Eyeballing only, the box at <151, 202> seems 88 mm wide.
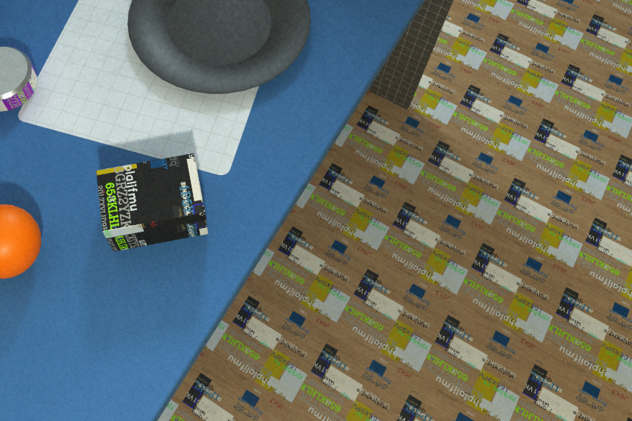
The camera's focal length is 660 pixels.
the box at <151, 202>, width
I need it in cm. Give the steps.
Depth ≈ 73.1 cm
Endpoints: (100, 211), (200, 193)
Span in the image = √((200 − 100)² + (211 − 193)²) = 102 px
Physical span = depth × span in the image ÷ focal length = 73.1 × 102 ÷ 660 = 11.3 cm
